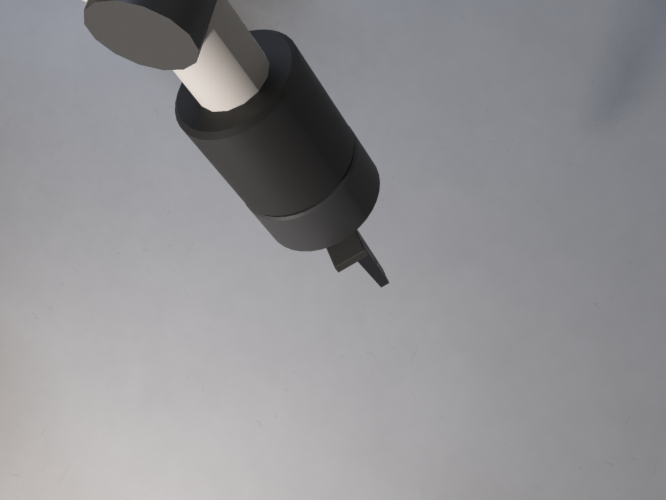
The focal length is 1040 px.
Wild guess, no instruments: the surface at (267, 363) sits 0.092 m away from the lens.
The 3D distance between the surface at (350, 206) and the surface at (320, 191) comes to 0.027 m.
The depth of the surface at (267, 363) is 0.856 m.
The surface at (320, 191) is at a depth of 0.57 m.
